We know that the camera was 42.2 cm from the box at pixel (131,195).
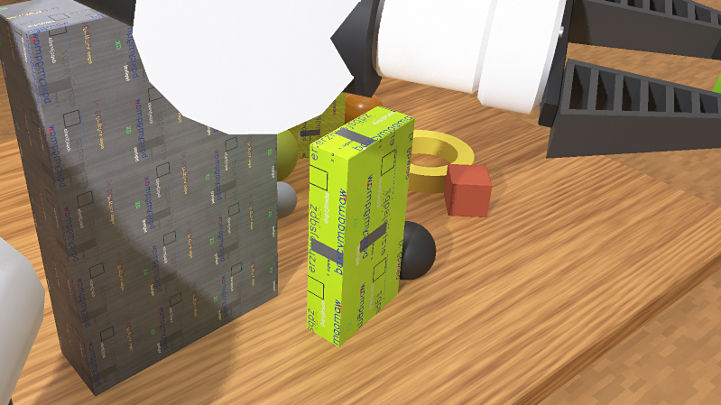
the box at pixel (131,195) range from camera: 42.2 cm
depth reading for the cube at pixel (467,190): 63.5 cm
